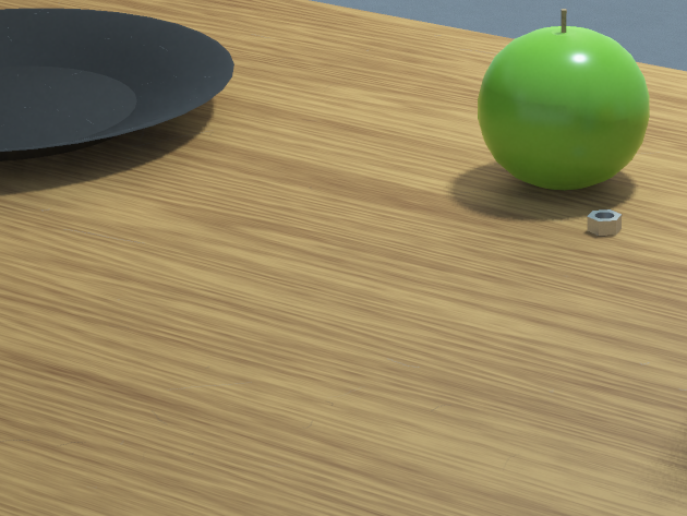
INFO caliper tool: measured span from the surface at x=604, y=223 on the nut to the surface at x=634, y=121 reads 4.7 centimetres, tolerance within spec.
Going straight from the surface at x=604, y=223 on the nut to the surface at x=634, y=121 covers 4.7 centimetres.
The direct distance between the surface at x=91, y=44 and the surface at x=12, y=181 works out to 14.7 centimetres.
